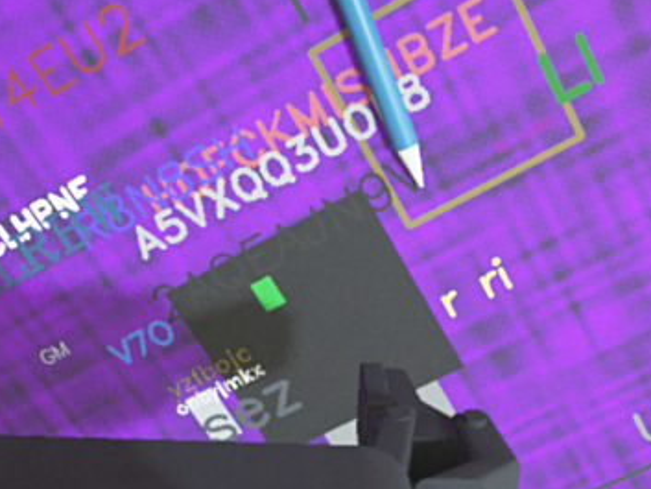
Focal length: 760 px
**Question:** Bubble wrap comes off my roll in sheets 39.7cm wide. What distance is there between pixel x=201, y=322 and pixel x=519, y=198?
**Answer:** 10.4cm.

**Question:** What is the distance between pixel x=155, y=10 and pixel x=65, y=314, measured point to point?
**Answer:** 9.9cm.

